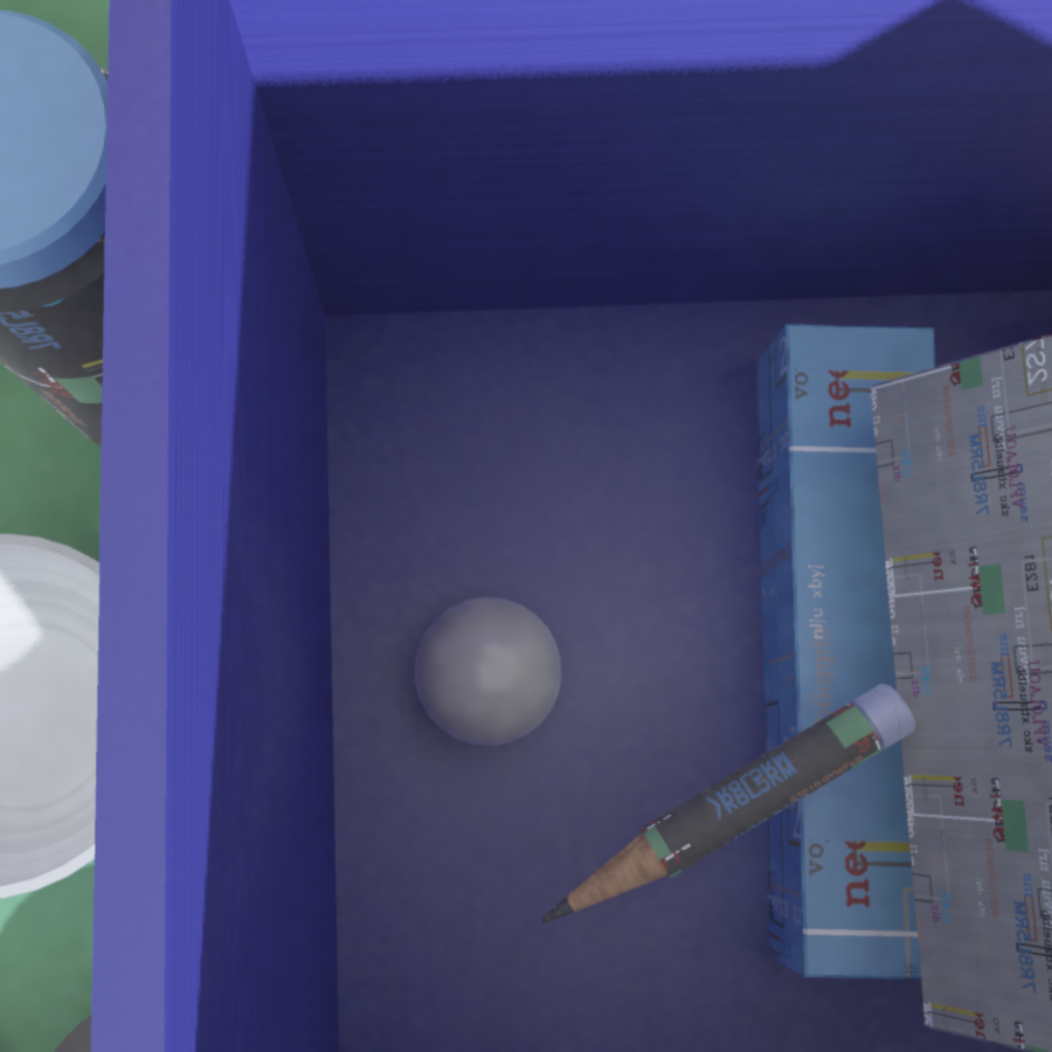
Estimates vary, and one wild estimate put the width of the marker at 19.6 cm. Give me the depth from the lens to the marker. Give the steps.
True size ≈ 1.3 cm
Edge pixels: (709, 788), (738, 836)
Size in the image = √((738 − 709)² + (836 − 788)²) = 56 px
Focal length ≈ 1230 px
Distance from the camera = focal length × true size / size in the image = 1230 × 1.3 / 56 = 28.6 cm
